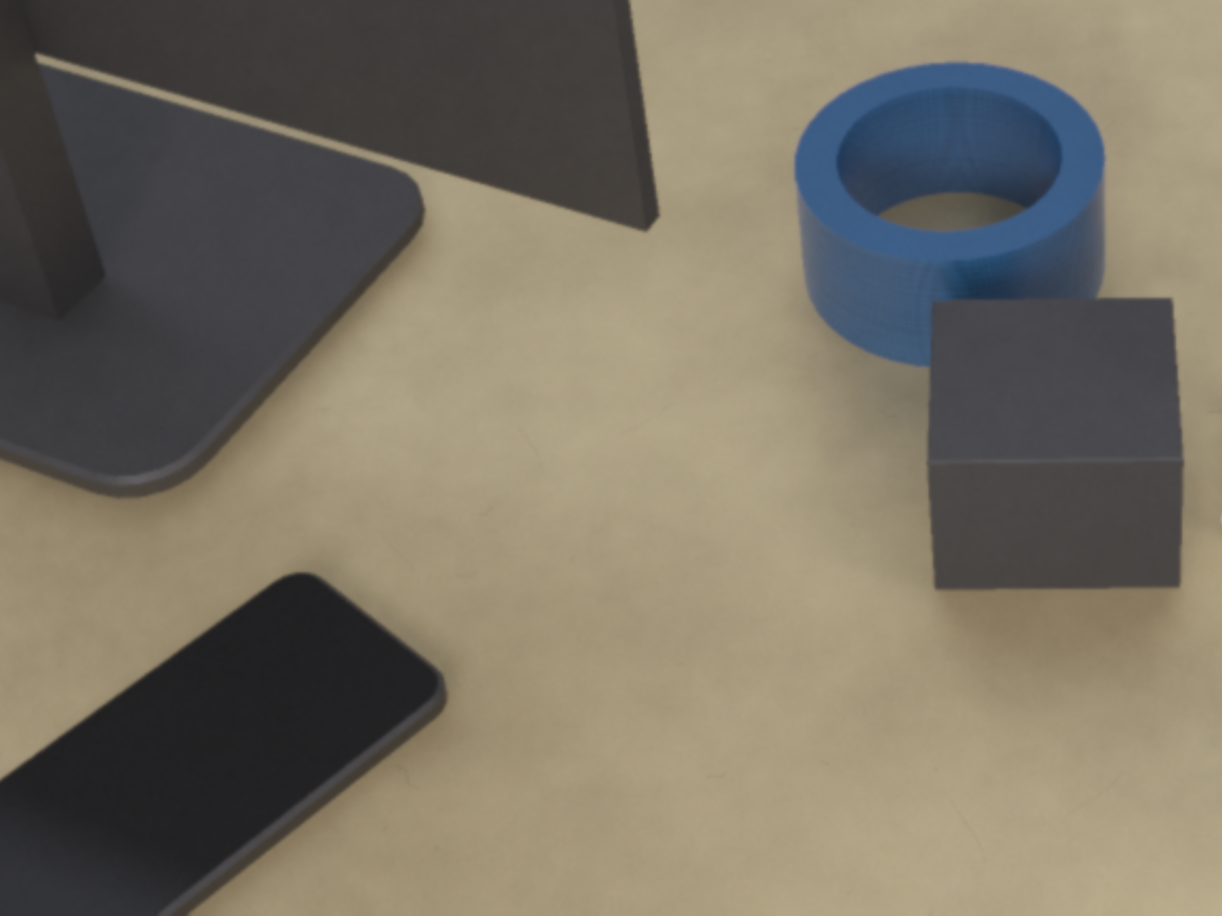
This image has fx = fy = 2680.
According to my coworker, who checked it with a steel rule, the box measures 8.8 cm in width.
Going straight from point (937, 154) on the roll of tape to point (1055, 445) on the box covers 22.7 cm.
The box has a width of 8.8 cm.
